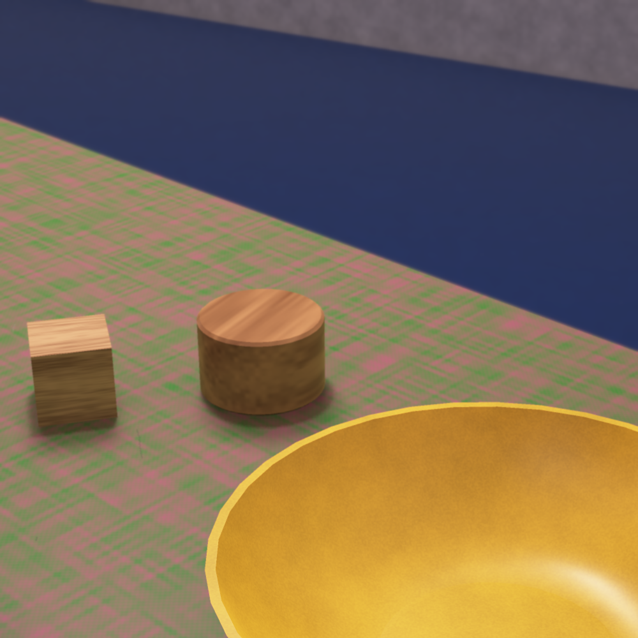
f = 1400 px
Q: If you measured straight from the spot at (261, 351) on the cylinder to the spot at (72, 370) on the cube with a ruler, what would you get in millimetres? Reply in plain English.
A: Straight line: 74 millimeters.
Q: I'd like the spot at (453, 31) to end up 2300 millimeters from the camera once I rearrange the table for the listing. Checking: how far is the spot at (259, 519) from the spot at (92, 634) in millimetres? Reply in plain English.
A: I'd say 64 millimeters.
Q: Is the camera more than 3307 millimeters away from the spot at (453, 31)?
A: yes
